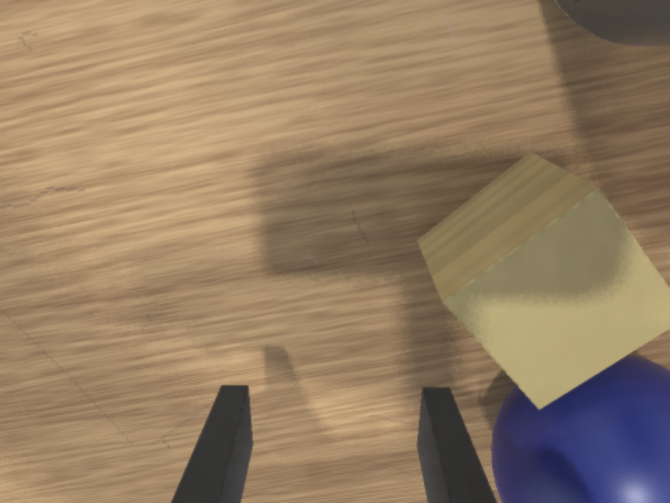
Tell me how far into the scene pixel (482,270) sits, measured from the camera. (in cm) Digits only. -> 8.9
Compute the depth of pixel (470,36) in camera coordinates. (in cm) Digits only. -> 10.3
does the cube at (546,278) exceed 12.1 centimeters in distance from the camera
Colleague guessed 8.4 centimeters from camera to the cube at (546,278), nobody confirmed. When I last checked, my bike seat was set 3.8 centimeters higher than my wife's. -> no
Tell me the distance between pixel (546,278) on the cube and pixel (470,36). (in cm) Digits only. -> 5.3
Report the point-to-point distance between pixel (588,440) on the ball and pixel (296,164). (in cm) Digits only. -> 8.3
